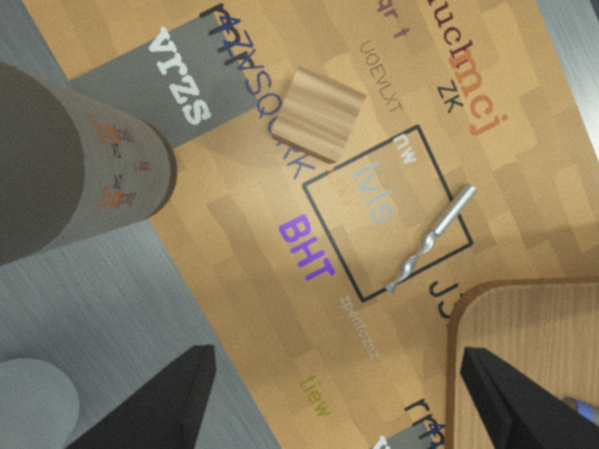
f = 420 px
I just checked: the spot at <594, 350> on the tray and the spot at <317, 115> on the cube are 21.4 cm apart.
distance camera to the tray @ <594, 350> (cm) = 24
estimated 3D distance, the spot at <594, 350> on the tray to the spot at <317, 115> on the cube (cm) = 21.4
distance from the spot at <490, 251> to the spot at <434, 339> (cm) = 6
